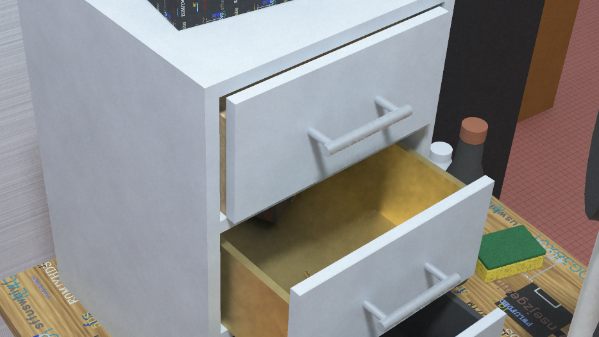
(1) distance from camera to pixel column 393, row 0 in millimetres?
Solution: 895
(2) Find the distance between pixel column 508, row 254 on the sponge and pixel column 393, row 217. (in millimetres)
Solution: 243
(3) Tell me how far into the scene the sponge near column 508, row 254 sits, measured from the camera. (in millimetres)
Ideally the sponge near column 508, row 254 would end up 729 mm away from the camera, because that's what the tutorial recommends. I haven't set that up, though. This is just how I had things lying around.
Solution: 1259
